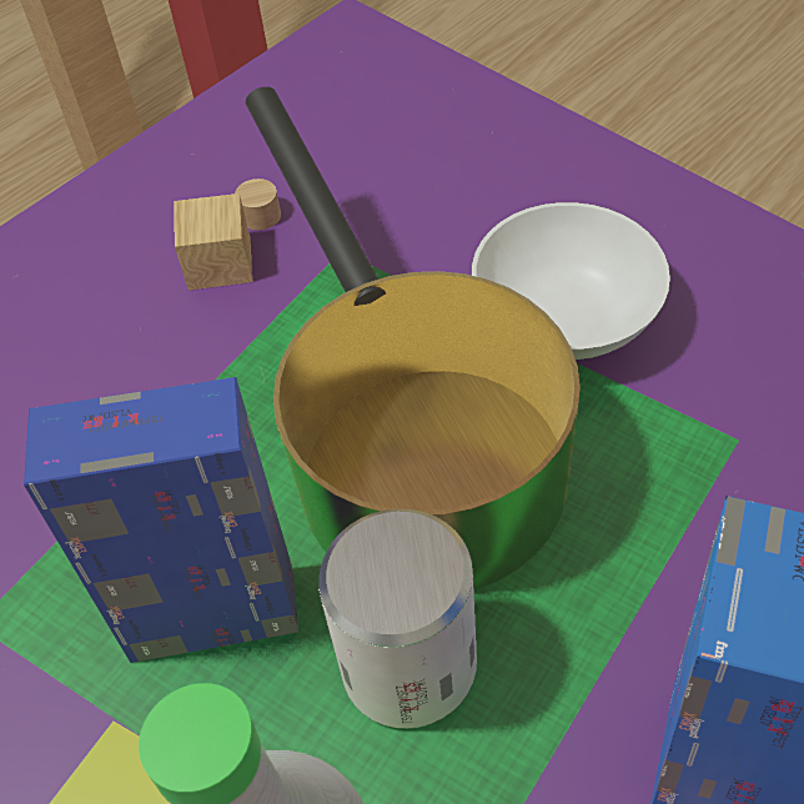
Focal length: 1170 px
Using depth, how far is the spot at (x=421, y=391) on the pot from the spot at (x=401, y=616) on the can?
approx. 0.236 meters
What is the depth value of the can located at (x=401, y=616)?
approx. 0.548 meters
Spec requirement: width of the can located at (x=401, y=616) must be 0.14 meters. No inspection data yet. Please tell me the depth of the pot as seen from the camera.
approx. 0.762 meters
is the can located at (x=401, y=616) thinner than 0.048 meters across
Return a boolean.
false
